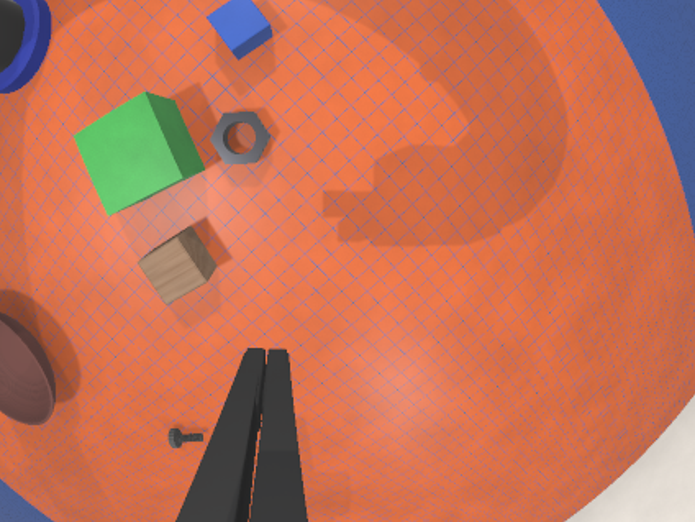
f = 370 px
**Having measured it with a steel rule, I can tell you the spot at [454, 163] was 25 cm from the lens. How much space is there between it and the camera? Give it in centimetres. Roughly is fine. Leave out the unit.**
25

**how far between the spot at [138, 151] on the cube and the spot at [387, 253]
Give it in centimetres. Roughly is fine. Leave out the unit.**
18

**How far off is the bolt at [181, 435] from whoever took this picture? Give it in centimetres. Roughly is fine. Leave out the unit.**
29

